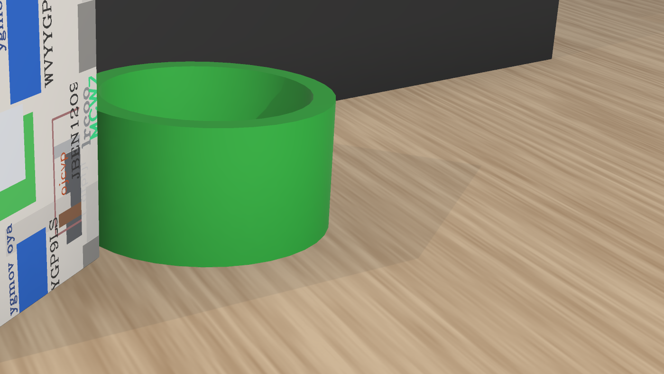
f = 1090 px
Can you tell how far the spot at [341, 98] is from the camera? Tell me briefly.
About 576 millimetres.
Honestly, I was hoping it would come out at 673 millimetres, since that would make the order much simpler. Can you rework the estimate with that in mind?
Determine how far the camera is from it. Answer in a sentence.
It's about 576 millimetres away.
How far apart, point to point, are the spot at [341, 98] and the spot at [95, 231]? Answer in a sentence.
I get 241 millimetres.
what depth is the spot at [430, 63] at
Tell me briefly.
Estimated at 619 millimetres.
